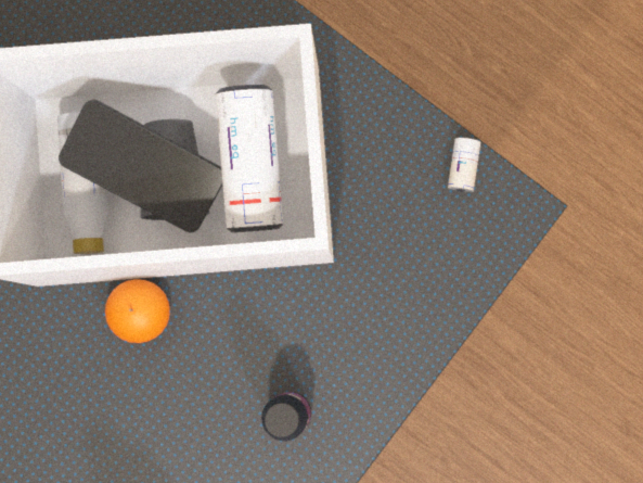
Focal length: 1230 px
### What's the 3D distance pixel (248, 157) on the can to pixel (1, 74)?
243 mm

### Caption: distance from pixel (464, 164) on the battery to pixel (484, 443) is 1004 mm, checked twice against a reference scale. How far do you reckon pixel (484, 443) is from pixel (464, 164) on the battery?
1004 mm

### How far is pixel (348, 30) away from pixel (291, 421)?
1211 mm

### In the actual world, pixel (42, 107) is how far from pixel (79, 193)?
115 mm

